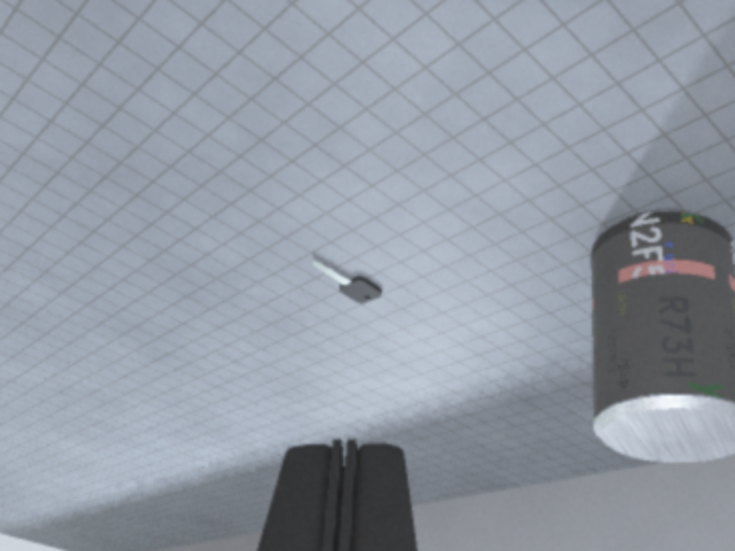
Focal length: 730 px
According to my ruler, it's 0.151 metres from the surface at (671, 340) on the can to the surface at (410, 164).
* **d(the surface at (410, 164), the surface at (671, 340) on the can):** 0.151 metres
